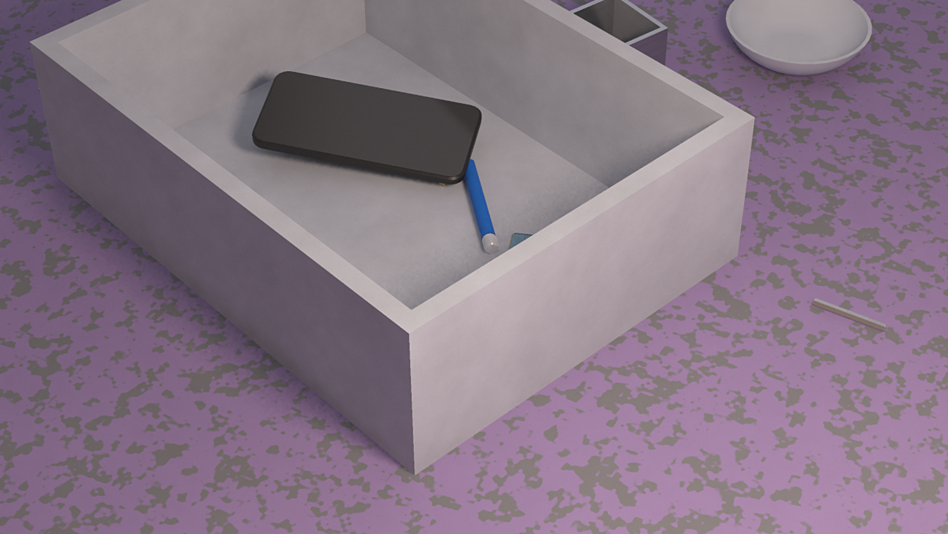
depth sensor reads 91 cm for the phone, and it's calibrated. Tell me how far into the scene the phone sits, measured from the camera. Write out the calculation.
Depth = 91.0 cm (given)
No estimate is needed, so the answer is 91.0 cm.
